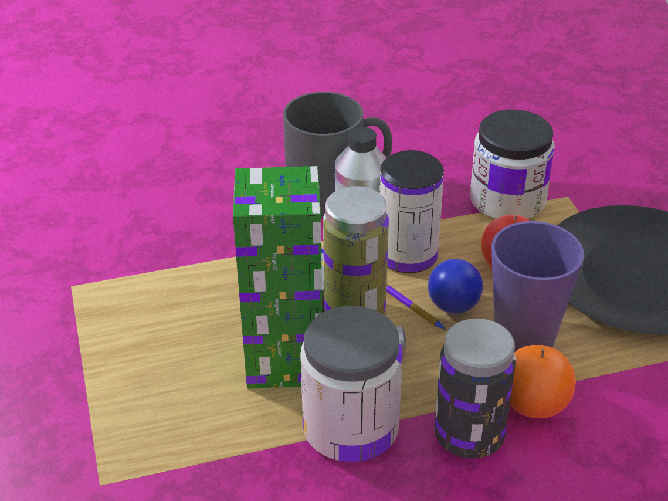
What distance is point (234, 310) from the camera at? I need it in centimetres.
115.8 centimeters
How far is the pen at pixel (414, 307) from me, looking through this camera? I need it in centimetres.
115 centimeters
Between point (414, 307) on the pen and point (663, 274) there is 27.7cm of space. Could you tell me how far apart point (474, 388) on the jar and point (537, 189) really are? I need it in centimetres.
37.1 centimeters
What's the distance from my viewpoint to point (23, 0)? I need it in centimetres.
169 centimeters
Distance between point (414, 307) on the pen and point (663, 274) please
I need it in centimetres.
27.7 centimeters
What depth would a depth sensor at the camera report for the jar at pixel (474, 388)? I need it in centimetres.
93.9 centimeters
